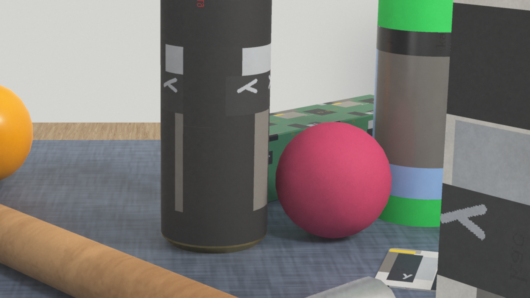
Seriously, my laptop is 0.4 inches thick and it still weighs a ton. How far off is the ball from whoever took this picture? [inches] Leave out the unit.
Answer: 20.3
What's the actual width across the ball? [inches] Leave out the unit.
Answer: 2.2
